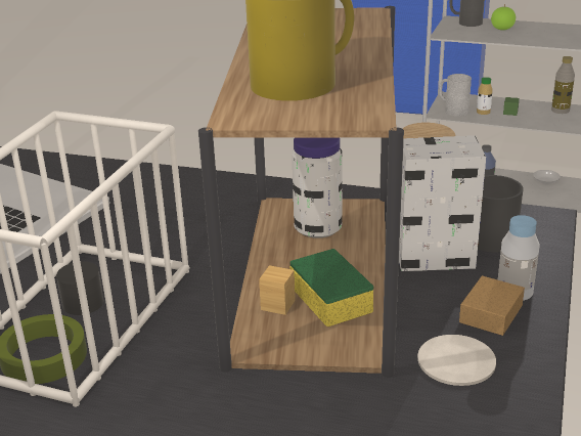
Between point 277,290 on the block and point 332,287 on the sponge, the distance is 65 mm.
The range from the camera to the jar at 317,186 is 1170 mm.
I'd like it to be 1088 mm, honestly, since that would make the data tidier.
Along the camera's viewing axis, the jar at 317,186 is 1170 mm out.
